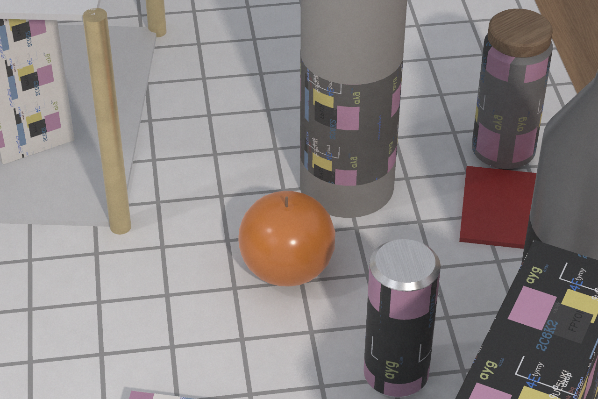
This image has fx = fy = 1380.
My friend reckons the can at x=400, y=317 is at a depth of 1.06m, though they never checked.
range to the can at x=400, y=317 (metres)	1.03
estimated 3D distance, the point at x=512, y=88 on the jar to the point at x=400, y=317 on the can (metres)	0.292
